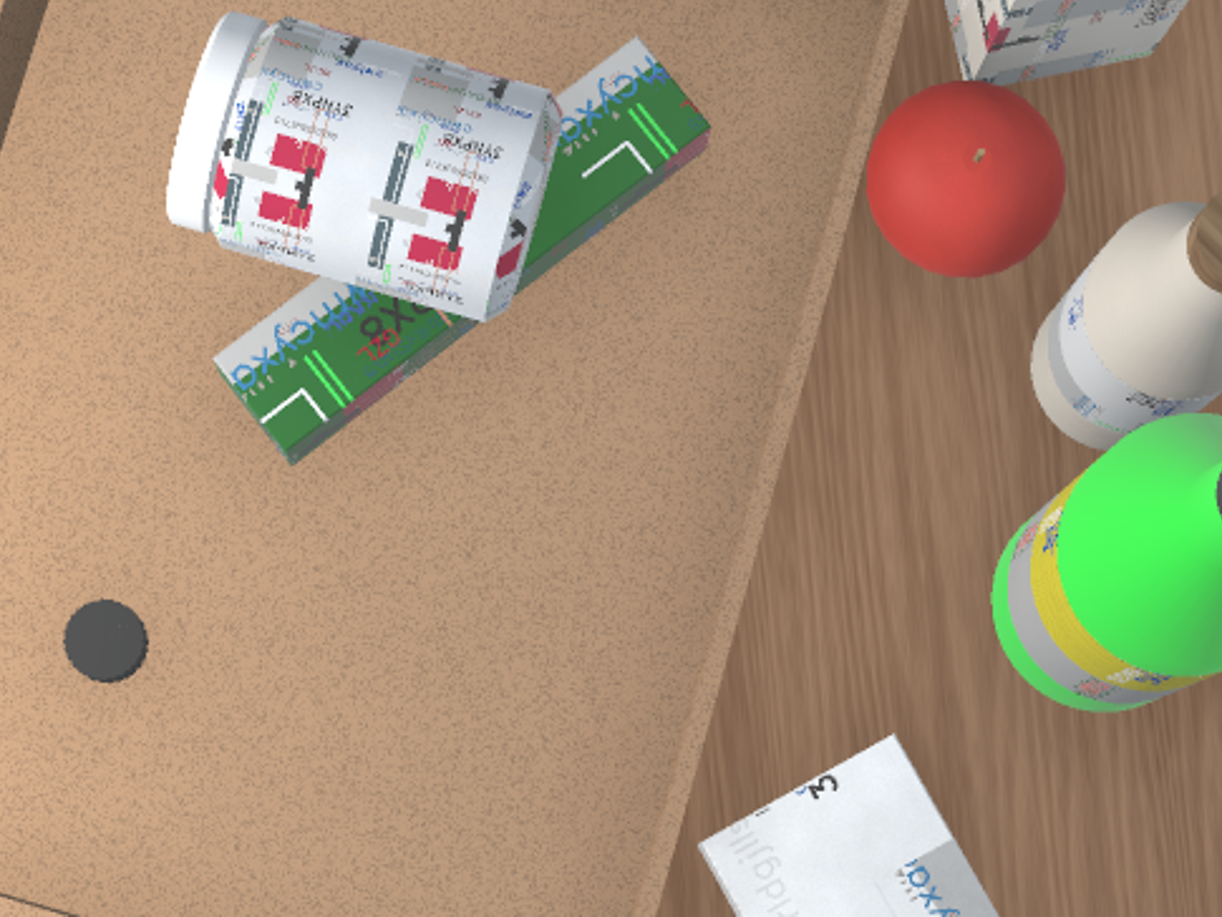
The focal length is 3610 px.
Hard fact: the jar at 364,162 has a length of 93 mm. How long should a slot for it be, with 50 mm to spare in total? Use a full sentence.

Going by the figure you gave, it's 143 mm.

